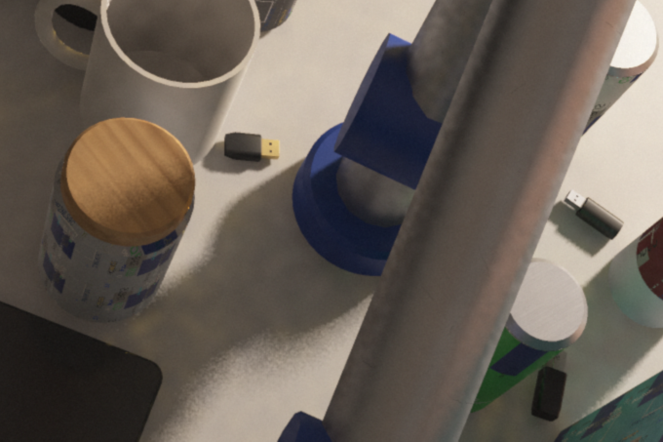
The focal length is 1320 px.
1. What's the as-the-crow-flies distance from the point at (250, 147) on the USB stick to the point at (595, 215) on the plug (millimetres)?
237
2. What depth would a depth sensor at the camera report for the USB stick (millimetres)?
838
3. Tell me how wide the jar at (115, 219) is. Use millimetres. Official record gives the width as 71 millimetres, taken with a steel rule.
71
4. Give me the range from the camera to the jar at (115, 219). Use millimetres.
661
